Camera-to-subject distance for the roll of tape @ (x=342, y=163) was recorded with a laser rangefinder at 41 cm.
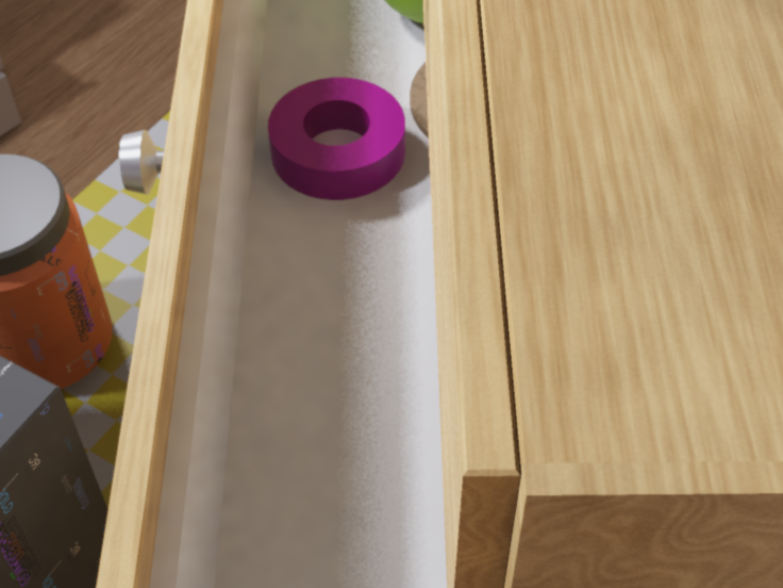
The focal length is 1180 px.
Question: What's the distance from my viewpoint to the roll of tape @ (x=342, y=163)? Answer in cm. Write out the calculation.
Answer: Depth: about 41.0 cm (from the question)
So the depth is 41.0 cm.
